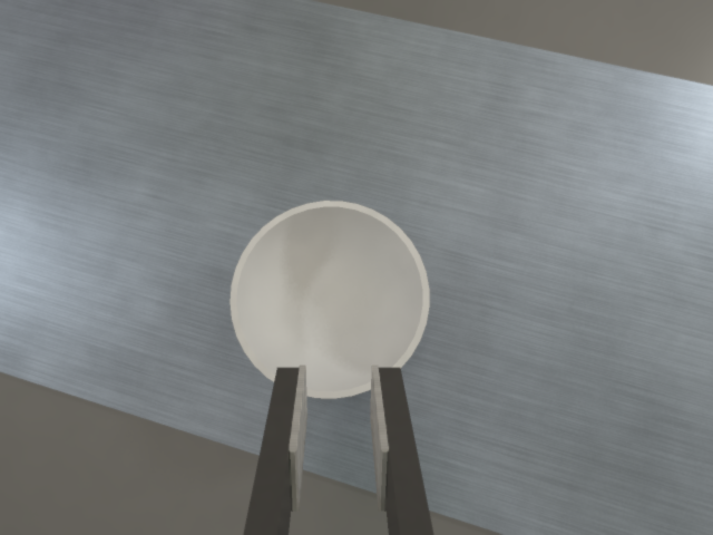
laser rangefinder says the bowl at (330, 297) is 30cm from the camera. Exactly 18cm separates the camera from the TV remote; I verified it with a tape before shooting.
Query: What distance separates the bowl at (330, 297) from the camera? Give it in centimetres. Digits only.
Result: 30
